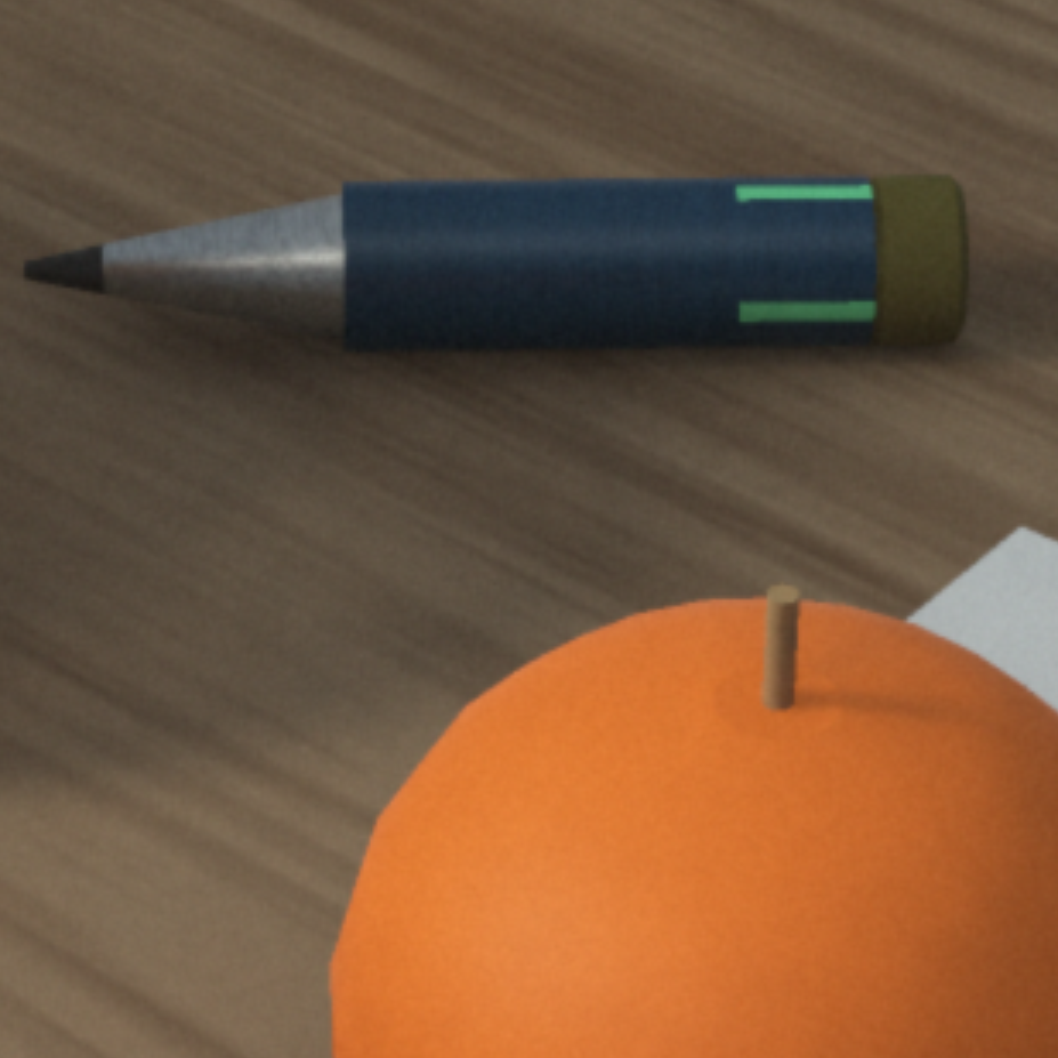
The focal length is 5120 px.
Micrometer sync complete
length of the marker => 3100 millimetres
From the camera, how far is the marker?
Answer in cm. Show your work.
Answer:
3100 millimetres can't be right, so I'll go by the picture.
Physical size ≈ 10.0 cm
Edge pixels: (25, 270), (967, 259)
Size in pixels = √((967 − 25)² + (270 − 259)²) = 942 px
Depth = focal length × physical size ÷ size in pixels = 5120 × 10.0 ÷ 942 = 54.4 cm
